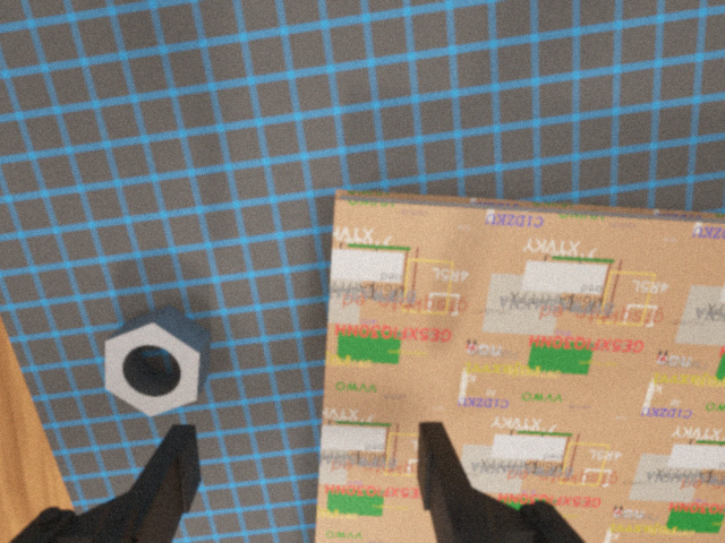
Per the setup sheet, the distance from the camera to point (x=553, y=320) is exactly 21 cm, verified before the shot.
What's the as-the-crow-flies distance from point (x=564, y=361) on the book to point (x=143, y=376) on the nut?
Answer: approx. 19.1 cm
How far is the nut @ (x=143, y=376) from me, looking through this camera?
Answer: approx. 23.1 cm
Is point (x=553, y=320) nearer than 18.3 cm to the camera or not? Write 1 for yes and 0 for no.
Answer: 0
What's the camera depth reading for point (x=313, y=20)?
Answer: approx. 19.7 cm
